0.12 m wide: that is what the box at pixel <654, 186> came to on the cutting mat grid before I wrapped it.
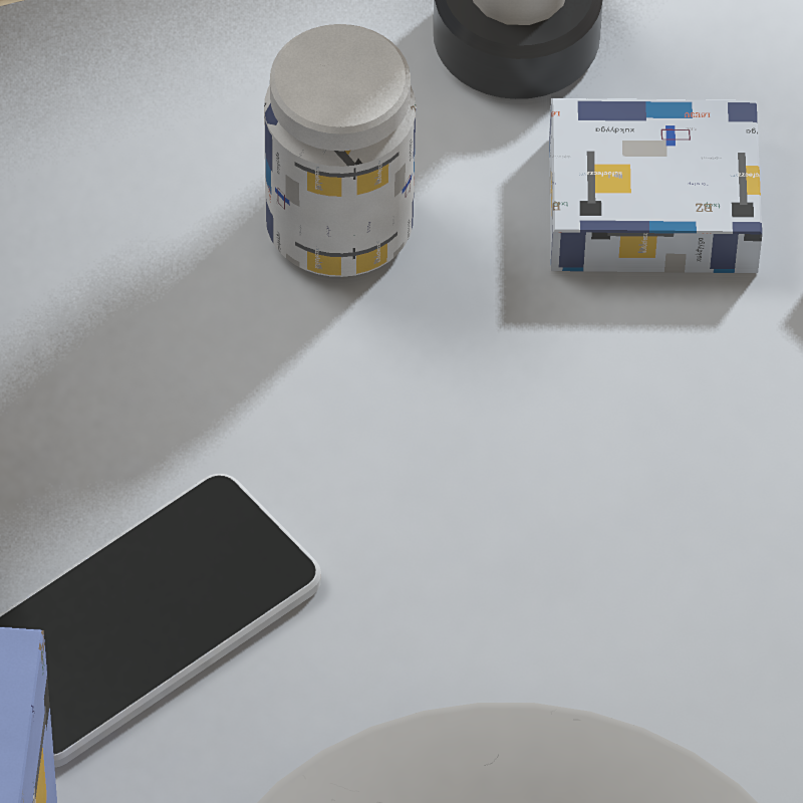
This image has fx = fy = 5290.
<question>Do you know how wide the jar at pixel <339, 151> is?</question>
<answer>Around 0.08 m.</answer>
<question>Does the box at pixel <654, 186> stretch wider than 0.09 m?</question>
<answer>Yes.</answer>
